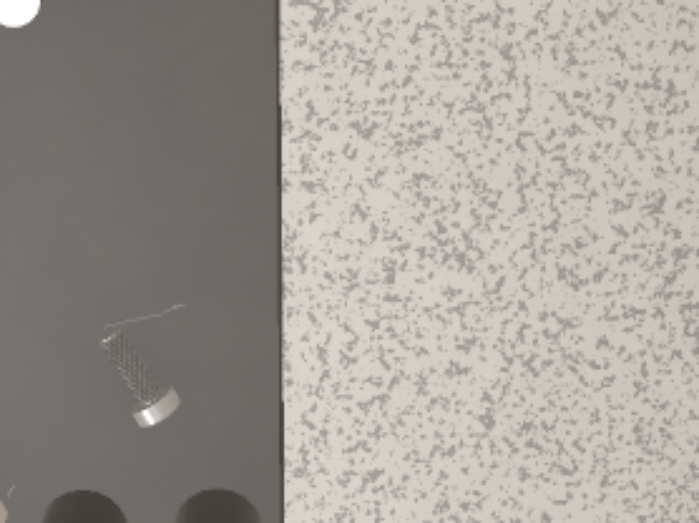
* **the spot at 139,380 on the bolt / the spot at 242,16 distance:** 147 mm
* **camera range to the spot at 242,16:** 456 mm
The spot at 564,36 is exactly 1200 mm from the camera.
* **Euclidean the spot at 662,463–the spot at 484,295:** 262 mm
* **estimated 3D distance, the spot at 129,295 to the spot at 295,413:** 781 mm
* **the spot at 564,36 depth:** 1200 mm
